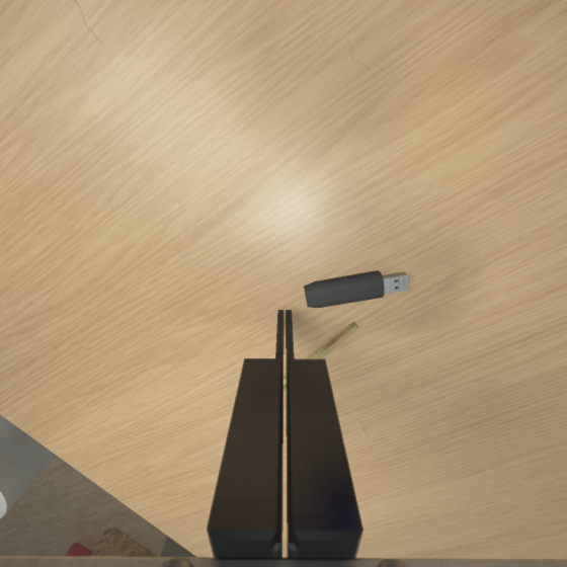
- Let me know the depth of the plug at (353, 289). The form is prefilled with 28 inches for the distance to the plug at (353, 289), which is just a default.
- The z-distance from the camera to the plug at (353, 289) is 4.6 inches.
